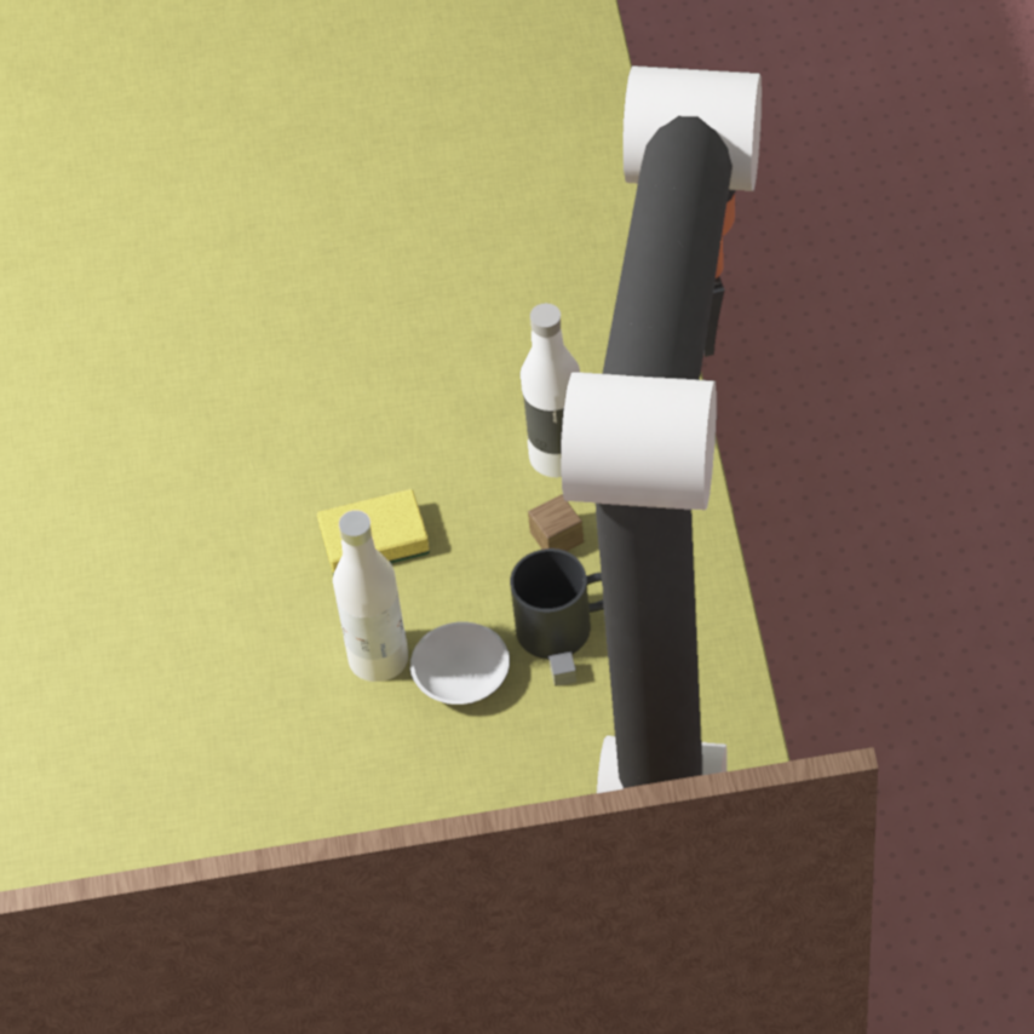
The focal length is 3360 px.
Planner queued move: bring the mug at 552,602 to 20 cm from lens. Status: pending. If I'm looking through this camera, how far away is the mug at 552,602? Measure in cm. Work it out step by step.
Physical size: about 7.5 cm
Edge pixels: (512, 607), (588, 599)
Size in pixels = sqrt((588 - 512)^2 + (607 - 599)^2) = 76 px
Depth = focal length * physical size / size in pixels = 3360 * 7.5 / 76 = 331.6 cm
